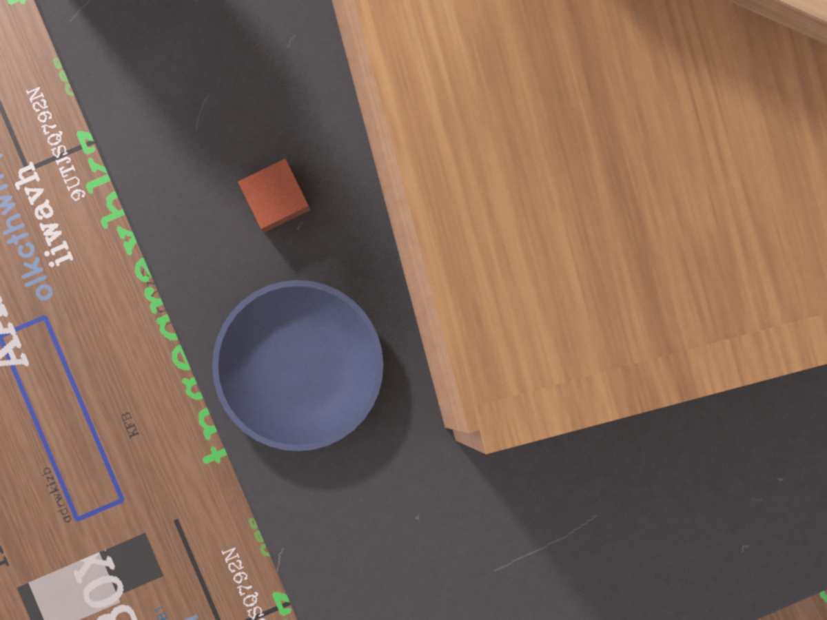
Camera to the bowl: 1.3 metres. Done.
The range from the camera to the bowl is 1.3 metres.
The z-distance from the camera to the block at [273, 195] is 1.3 metres.
